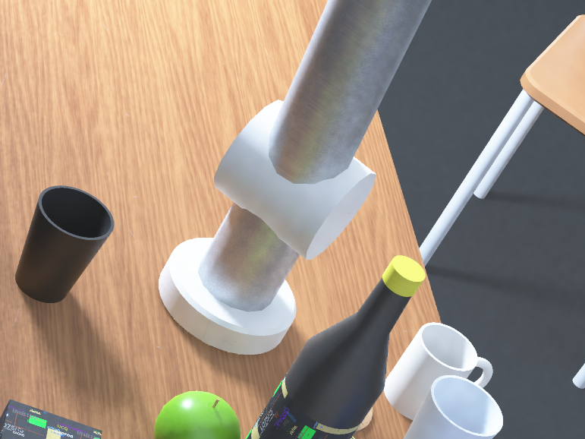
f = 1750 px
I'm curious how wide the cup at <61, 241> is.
0.2 feet
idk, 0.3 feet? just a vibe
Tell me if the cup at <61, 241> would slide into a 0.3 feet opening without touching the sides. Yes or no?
Yes
